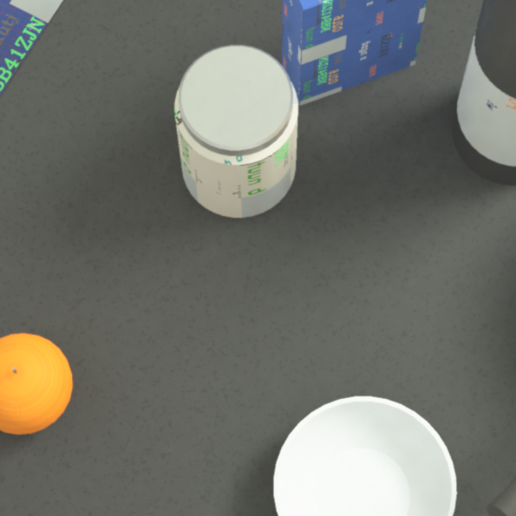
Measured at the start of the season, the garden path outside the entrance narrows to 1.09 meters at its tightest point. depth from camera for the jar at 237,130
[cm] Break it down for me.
Real size: about 8.2 cm
Edges: (177, 131), (297, 131)
Size in pixels = 297 - 177 = 120 px
Focal length: about 1740 px
Distance = focal length * real size / size in pixels = 1740 * 8.2 / 120 = 118.9 cm
